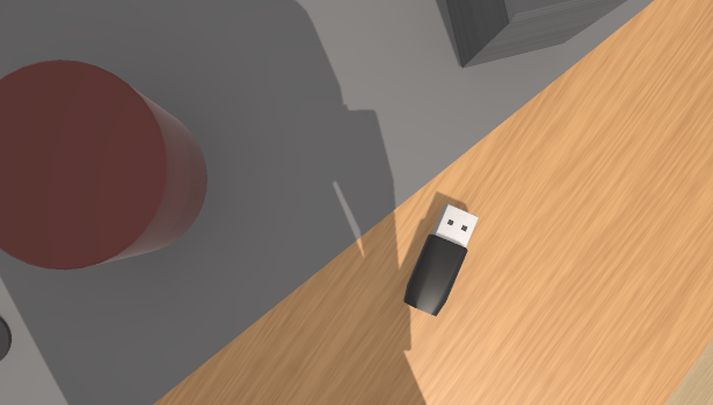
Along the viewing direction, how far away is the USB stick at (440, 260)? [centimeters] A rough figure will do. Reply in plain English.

14 cm from the camera.

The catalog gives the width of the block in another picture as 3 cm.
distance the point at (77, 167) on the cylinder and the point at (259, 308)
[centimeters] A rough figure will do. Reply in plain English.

About 8 cm.

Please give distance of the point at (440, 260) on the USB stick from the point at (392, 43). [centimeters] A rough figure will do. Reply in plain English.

~8 cm

